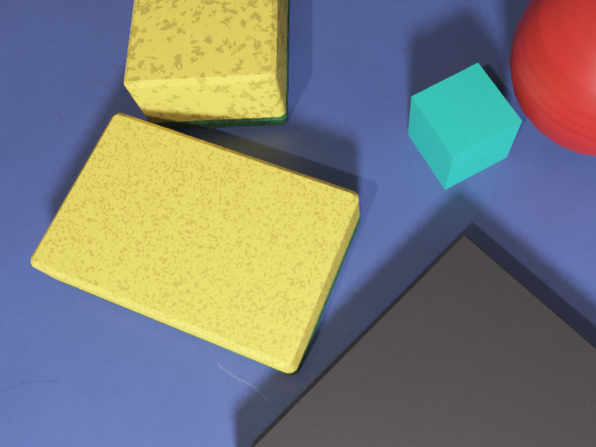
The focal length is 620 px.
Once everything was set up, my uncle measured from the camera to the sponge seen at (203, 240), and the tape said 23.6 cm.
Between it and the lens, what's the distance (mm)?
236 millimeters
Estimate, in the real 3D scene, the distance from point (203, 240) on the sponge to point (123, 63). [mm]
116 millimeters
